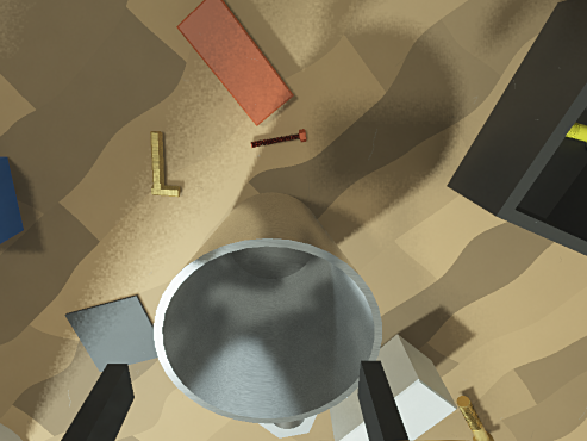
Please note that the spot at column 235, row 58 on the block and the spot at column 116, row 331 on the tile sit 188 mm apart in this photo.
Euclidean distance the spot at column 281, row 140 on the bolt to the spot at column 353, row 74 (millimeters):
50
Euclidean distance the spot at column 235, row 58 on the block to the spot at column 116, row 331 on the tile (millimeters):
188
